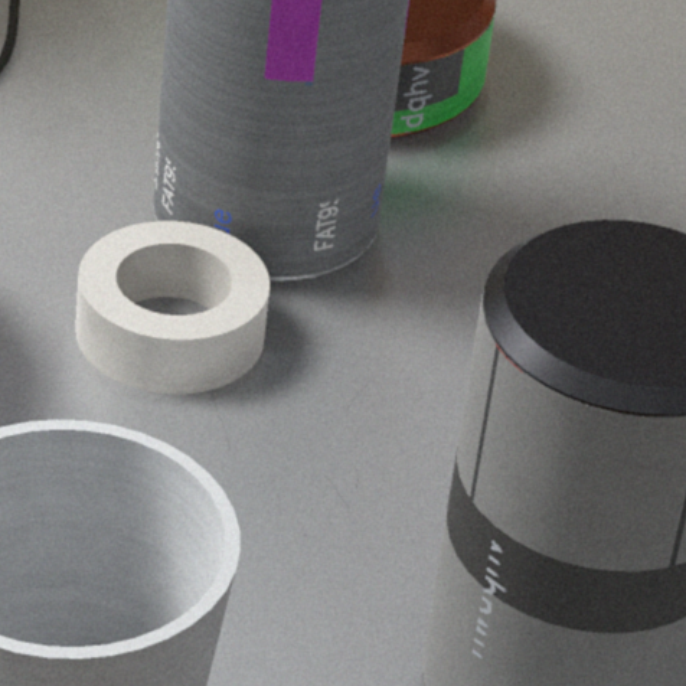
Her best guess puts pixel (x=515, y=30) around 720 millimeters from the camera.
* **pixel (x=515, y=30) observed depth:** 912 millimeters
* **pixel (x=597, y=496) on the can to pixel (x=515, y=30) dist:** 342 millimeters
